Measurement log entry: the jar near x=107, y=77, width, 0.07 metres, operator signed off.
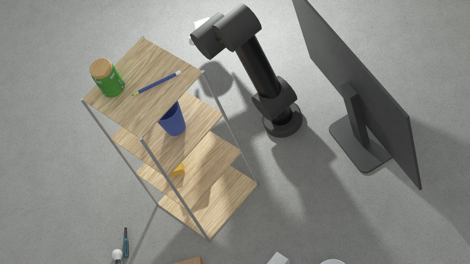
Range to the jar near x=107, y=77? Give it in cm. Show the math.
Actual size: about 7.0 cm (your figure)
Edges: (96, 84), (117, 71)
Apparent size = sqrt((117 - 96)^2 + (84 - 71)^2) = 25 px
Focal length: about 850 px
Distance = focal length * actual size / apparent size = 850 * 7.0 / 25 = 238.0 cm
